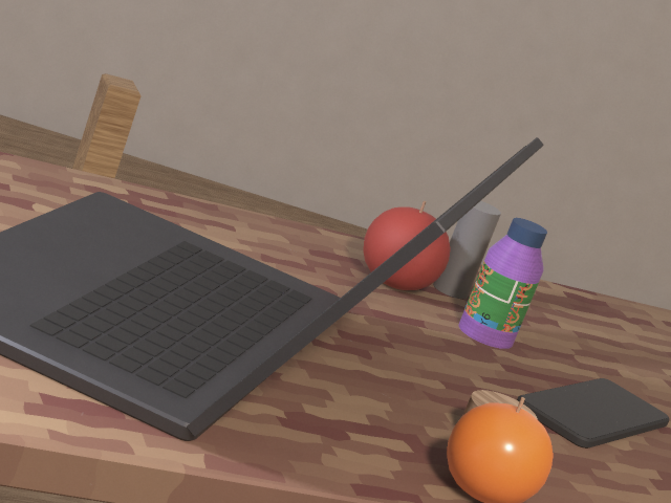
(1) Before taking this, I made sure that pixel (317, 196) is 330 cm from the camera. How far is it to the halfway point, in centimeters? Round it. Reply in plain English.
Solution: Going by the figure you gave, it's 165 cm.
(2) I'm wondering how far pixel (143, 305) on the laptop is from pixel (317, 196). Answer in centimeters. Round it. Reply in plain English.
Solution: Going straight from pixel (143, 305) on the laptop to pixel (317, 196) covers 247 cm.
